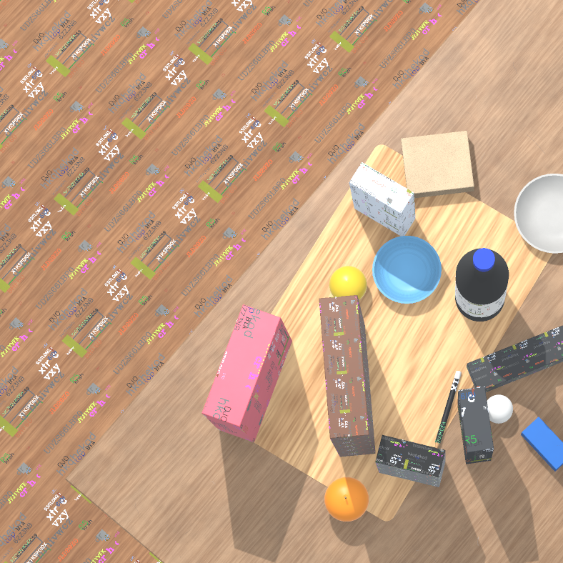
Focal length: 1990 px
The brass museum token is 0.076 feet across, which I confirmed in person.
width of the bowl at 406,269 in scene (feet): 0.3
